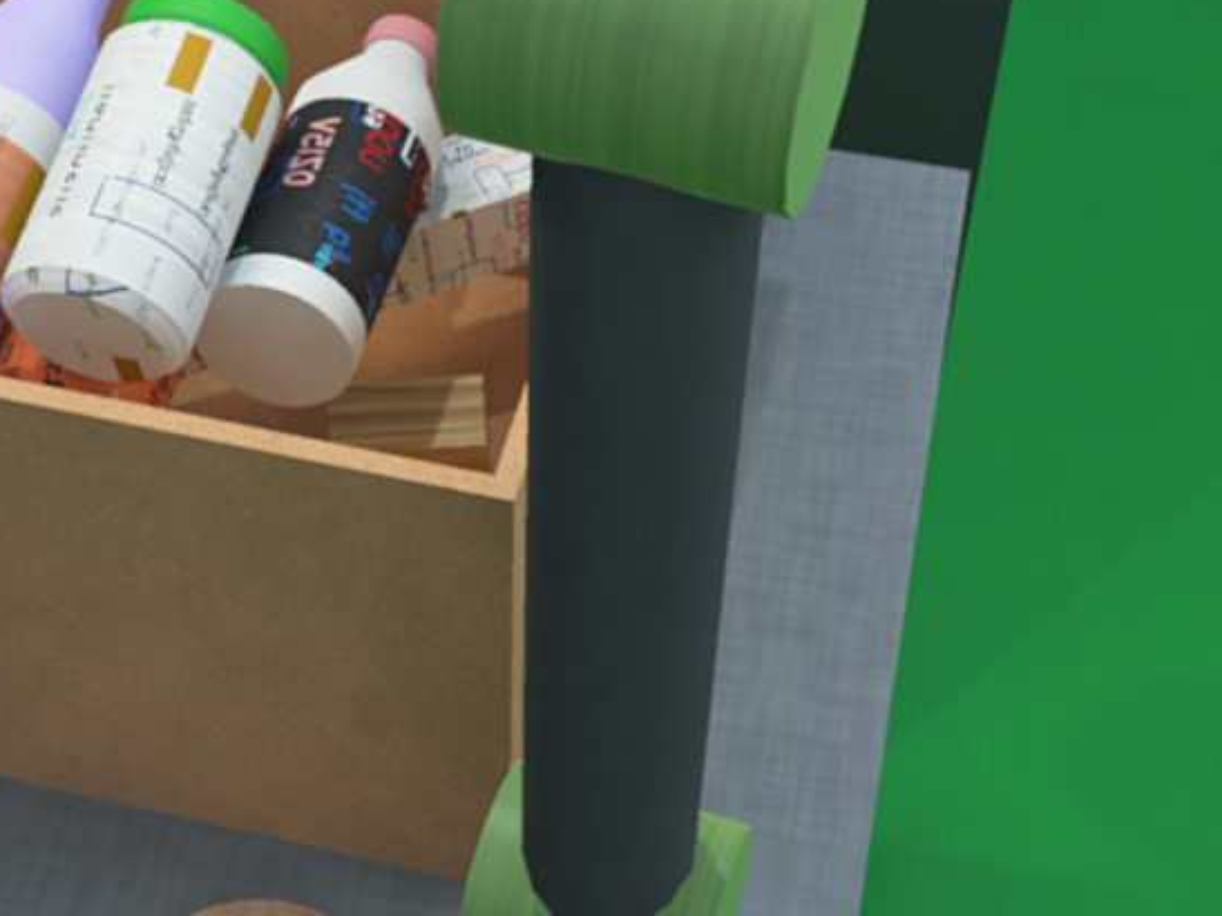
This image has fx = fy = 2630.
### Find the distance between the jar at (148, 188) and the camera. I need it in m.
0.861

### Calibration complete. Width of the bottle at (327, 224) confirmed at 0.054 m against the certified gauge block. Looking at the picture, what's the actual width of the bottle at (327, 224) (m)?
0.054

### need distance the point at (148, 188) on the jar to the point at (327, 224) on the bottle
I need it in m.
0.073

